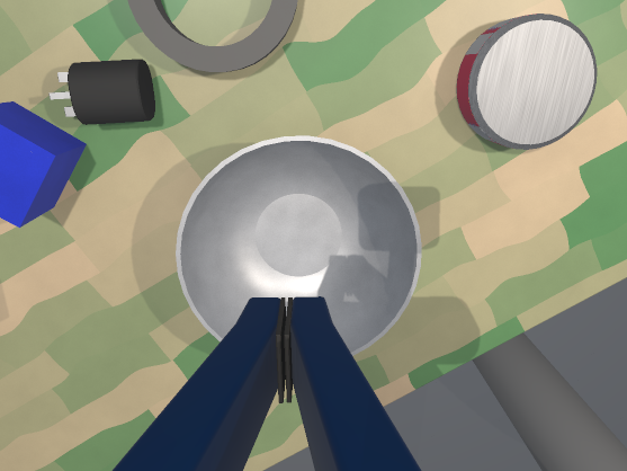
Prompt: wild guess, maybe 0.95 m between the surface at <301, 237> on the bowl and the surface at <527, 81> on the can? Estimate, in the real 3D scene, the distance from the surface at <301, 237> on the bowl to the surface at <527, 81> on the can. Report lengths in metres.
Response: 0.19 m

